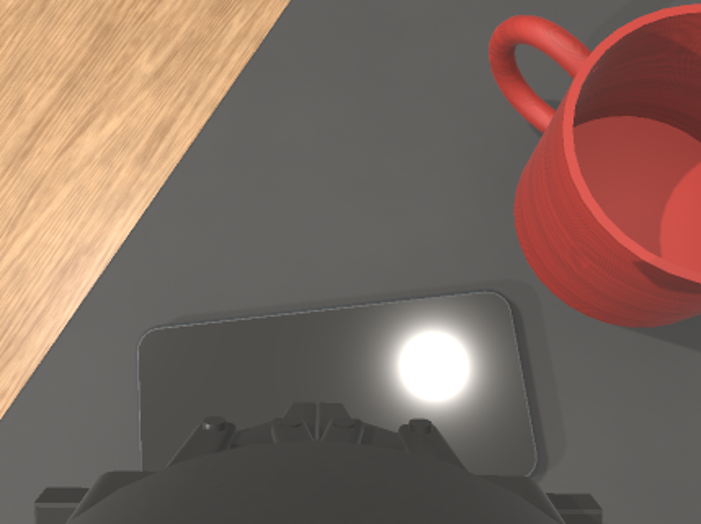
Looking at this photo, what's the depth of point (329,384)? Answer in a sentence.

The camera sees point (329,384) at a depth of 11 inches.

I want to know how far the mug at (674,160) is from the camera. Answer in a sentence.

The mug at (674,160) sits 11.7 inches from the camera.

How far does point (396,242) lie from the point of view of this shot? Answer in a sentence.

The range from the camera to point (396,242) is 11.8 inches.

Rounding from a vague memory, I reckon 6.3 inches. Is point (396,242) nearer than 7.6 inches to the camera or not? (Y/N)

N

